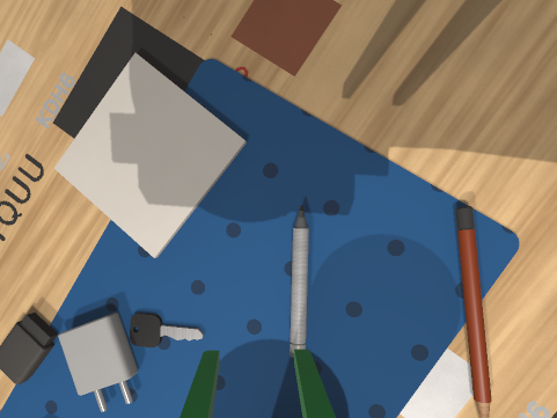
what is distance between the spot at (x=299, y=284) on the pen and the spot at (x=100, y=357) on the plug 5.2 inches
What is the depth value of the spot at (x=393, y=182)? 8.5 inches
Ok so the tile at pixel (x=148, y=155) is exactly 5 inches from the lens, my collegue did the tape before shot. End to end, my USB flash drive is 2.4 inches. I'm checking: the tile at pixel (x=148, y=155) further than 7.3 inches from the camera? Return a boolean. False
